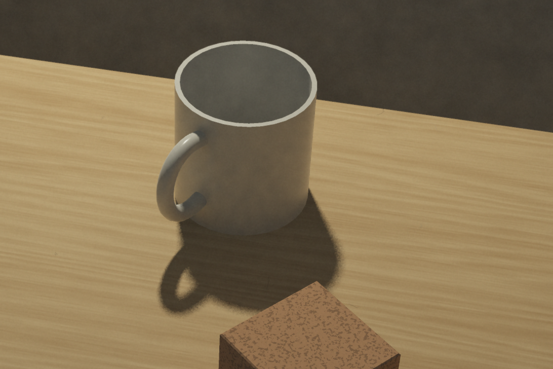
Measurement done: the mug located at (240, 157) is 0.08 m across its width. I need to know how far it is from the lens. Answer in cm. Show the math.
Physical span ≈ 8.0 cm (from the question)
Opposite edges: (174, 126), (311, 149)
Span in pixels = √((311 - 174)² + (149 - 126)²) = 139 px
Focal length ≈ 1390 px
Depth = focal length × physical span / span in pixels = 1390 × 8.0 / 139 = 80.0 cm
